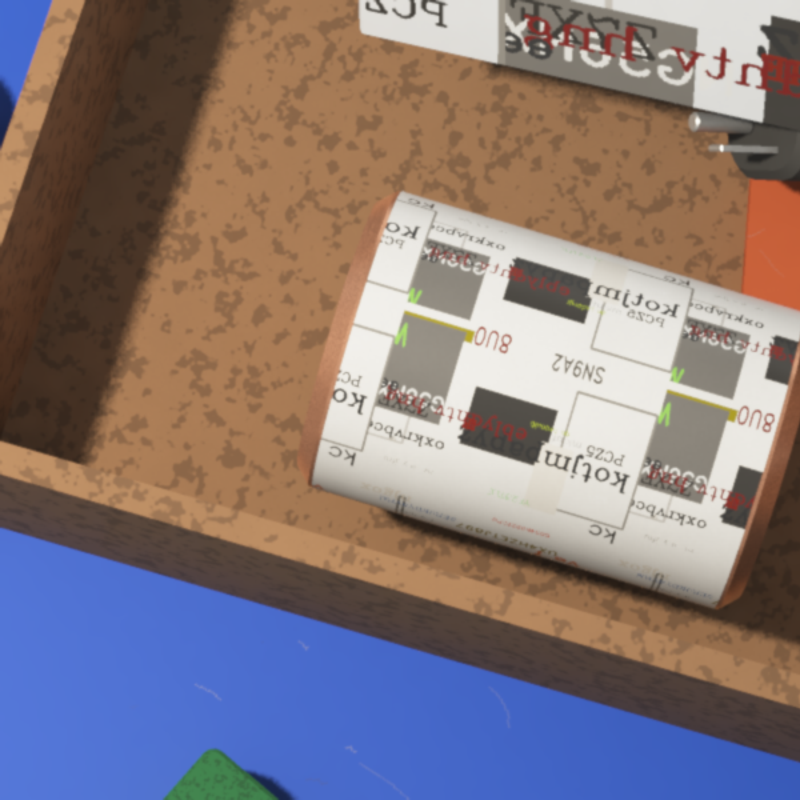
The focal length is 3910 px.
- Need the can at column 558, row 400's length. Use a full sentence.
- The overall length of the can at column 558, row 400 works out to 109 millimetres.
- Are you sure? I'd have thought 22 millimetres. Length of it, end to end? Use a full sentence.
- The span of the can at column 558, row 400 along its longest direction is 109 millimetres.
